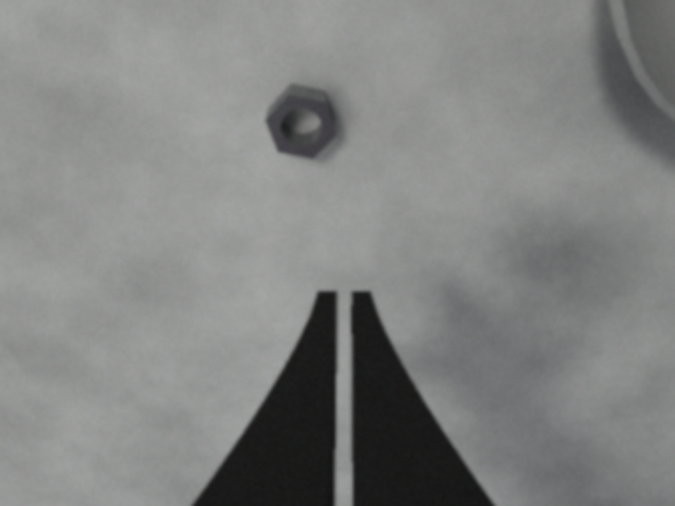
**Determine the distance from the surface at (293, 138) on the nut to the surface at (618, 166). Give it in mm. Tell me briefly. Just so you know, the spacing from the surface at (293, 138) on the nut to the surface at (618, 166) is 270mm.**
270mm, as you mentioned.

